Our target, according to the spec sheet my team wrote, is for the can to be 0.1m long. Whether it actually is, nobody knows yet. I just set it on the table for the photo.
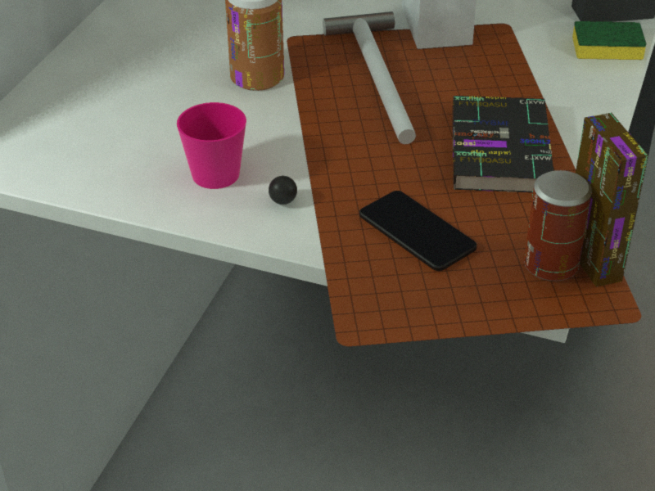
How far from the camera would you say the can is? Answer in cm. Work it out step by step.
Physical size ≈ 13.3 cm
Endpoints: (547, 280), (565, 171)
Size in the image = √((565 - 547)² + (280 - 171)²) = 110 px
Focal length ≈ 1200 px
Distance from the camera = focal length · physical size / size in the image = 1200 · 13.3 / 110 = 145.1 cm
